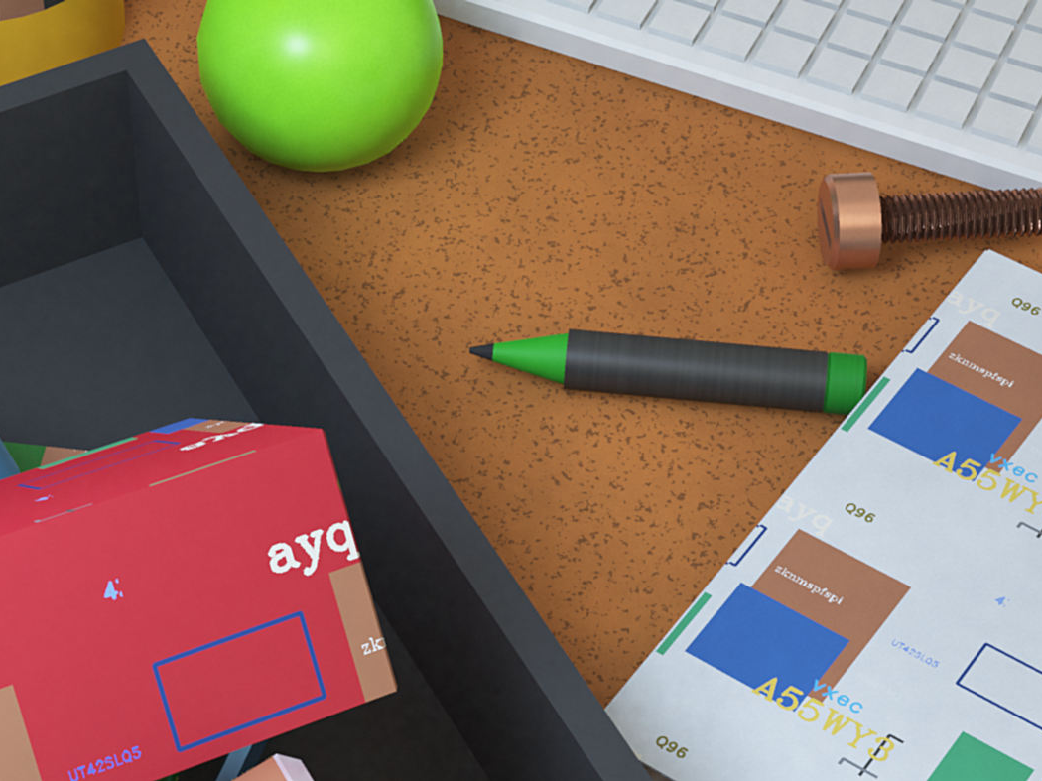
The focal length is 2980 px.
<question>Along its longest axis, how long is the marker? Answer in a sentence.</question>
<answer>It comes to about 12.1 cm.</answer>
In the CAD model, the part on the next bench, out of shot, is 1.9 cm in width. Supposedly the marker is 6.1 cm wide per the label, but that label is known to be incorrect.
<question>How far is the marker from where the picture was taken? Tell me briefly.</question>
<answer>About 90.1 cm from the camera.</answer>
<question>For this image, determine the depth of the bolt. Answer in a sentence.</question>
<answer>It's 93.9 cm away.</answer>
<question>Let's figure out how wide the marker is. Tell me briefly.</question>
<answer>Close to 1.8 cm.</answer>
